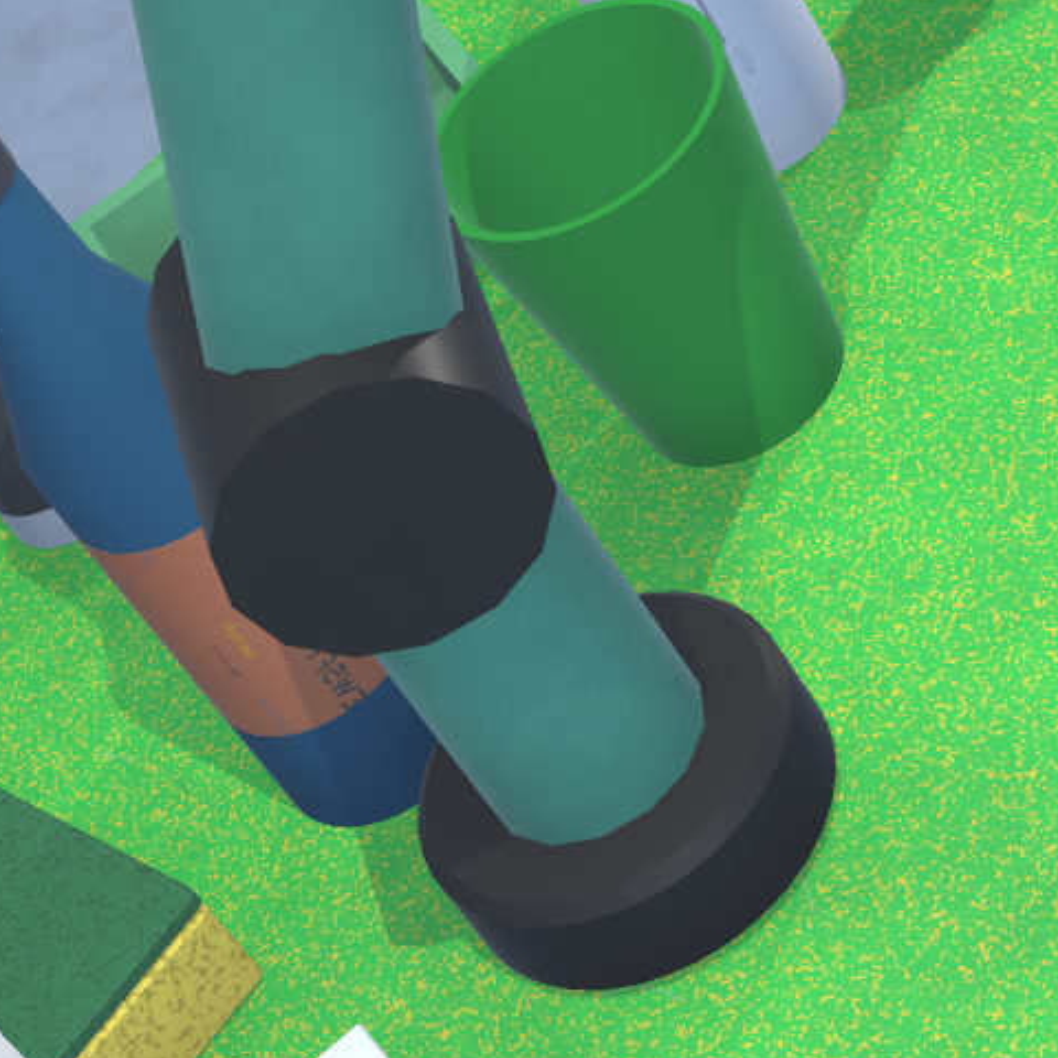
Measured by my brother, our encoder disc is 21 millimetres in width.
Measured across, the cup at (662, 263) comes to 75 millimetres.
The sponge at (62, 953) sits 1106 millimetres from the camera.
